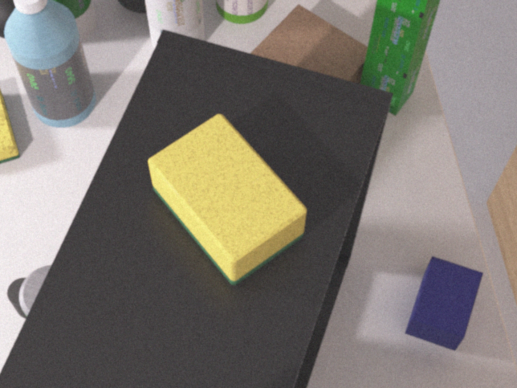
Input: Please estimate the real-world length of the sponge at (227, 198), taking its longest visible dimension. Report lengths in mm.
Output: Around 96 mm
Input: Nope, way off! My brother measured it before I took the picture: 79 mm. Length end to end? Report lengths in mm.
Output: 79 mm
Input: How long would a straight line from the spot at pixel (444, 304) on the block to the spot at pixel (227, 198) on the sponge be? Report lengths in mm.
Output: Around 281 mm
